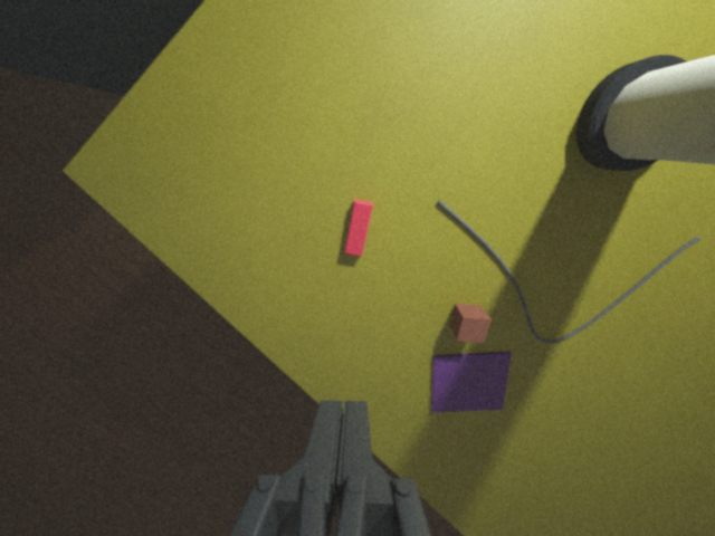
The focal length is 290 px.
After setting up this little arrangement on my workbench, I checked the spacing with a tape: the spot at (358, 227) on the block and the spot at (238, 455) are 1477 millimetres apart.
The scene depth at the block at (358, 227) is 267 millimetres.
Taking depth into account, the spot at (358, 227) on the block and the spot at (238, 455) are 1477 millimetres apart.
